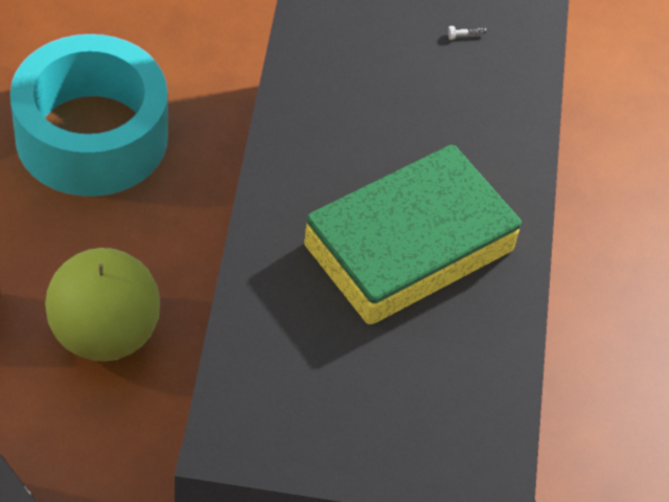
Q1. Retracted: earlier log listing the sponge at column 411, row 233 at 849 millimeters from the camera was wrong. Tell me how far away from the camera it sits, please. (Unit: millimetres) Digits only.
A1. 839

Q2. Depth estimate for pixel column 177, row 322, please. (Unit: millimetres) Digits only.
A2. 1103

